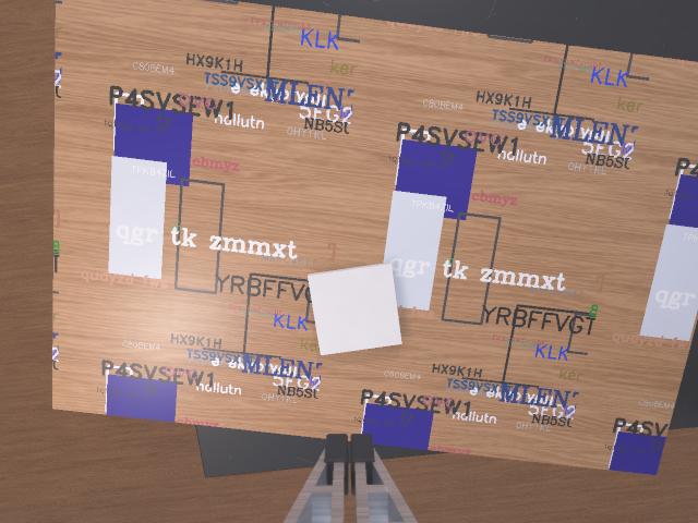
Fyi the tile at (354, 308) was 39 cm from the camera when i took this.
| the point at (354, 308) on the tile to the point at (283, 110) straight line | 18.6 cm |
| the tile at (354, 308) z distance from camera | 39 cm |
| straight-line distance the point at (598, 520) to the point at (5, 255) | 201.2 cm |
